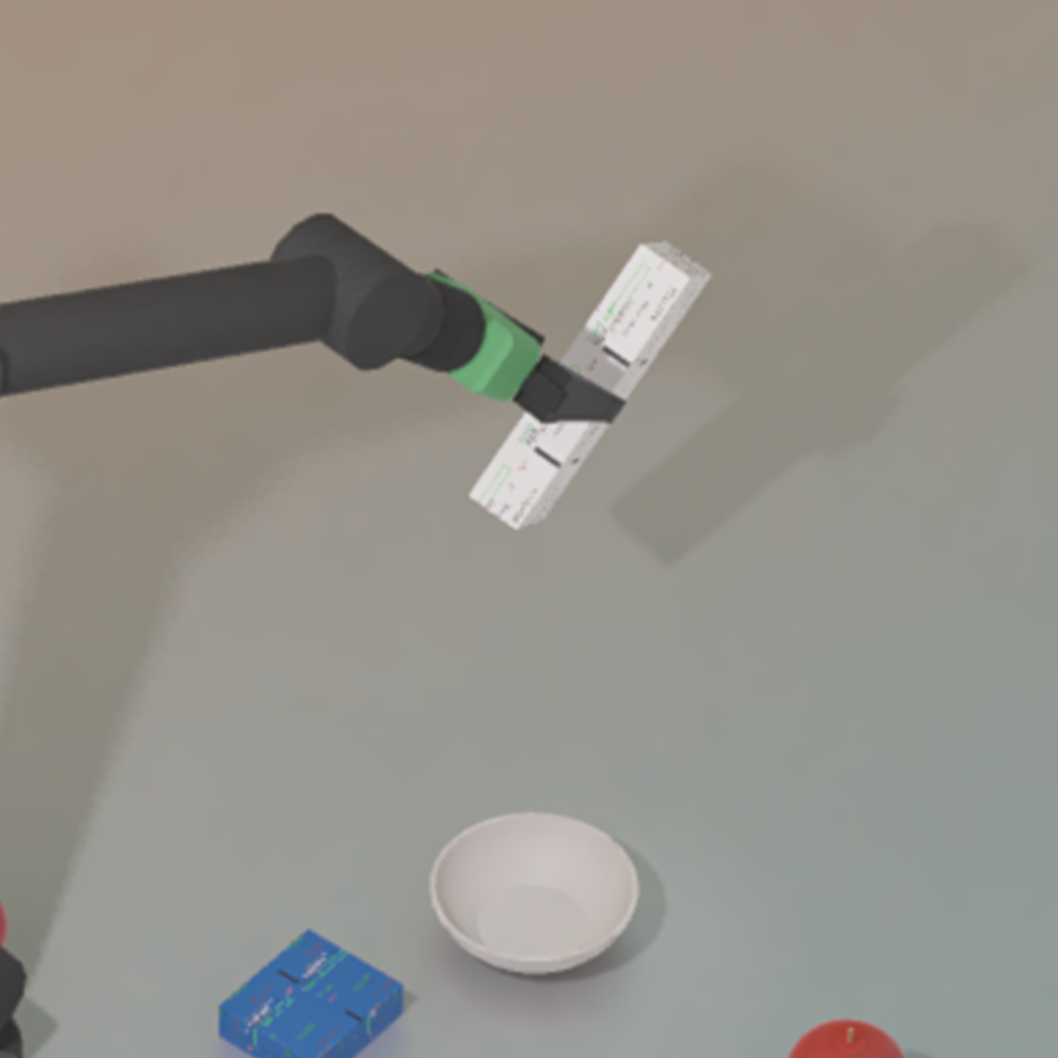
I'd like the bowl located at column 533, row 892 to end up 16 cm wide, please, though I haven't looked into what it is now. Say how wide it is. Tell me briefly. It's about 12 cm across.
